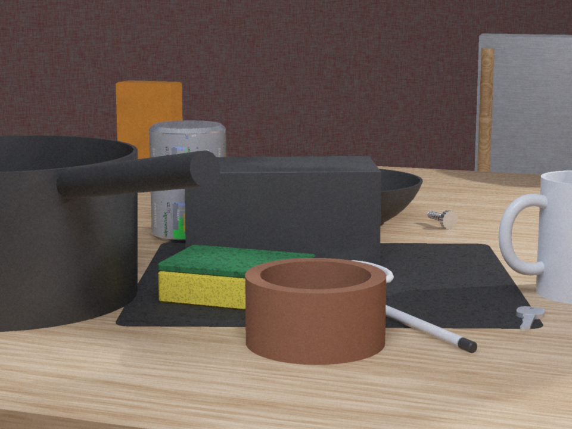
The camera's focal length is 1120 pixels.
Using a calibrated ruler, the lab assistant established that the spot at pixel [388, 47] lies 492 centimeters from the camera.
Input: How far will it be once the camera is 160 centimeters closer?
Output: 332 centimeters
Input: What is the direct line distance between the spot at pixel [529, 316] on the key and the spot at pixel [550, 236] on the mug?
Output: around 7.8 centimeters
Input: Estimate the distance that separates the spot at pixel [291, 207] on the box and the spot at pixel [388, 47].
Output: around 403.4 centimeters
